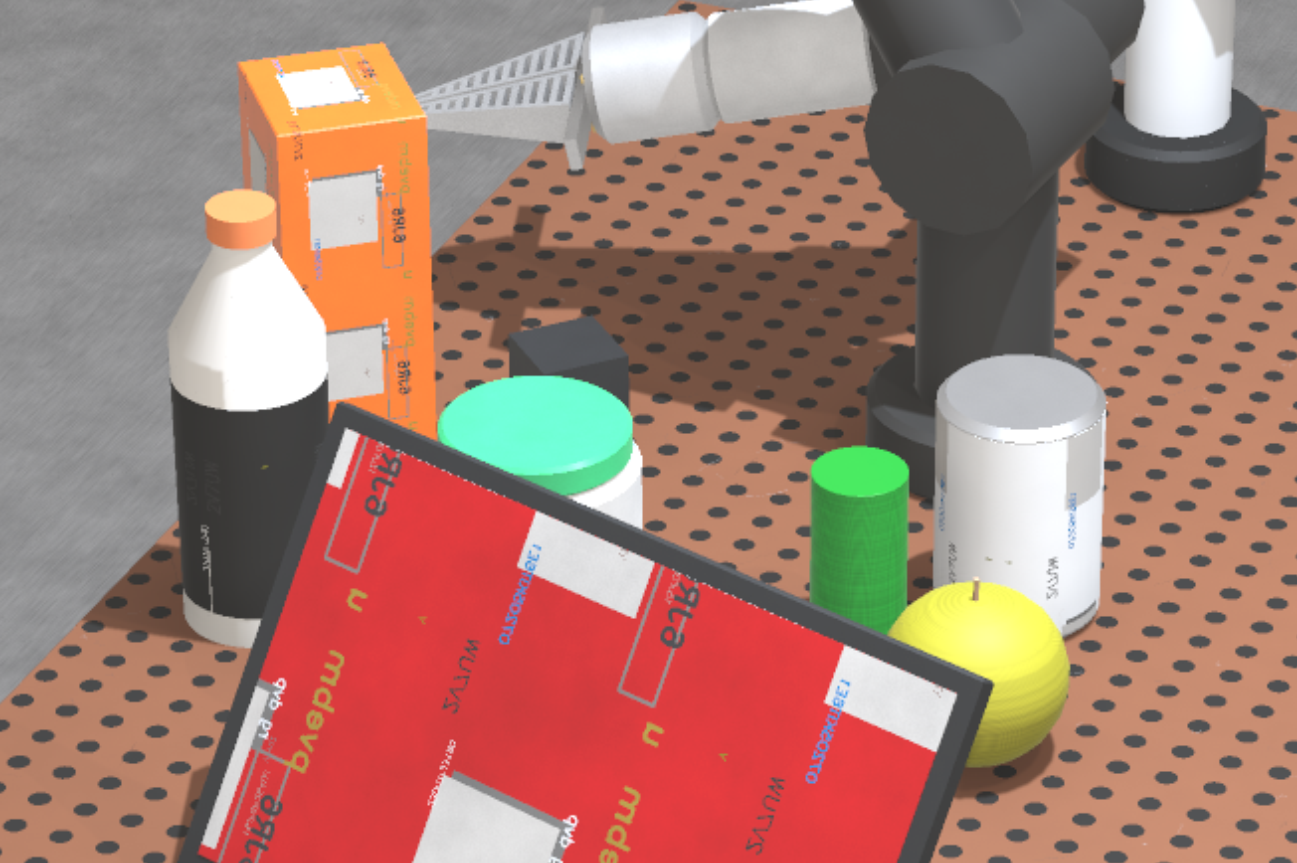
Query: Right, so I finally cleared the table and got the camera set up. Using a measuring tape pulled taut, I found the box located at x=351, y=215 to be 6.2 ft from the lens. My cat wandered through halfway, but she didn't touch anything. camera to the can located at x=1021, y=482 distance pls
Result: roughly 6 ft
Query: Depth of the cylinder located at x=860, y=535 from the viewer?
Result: roughly 6 ft
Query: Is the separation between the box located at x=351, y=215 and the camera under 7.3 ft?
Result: yes
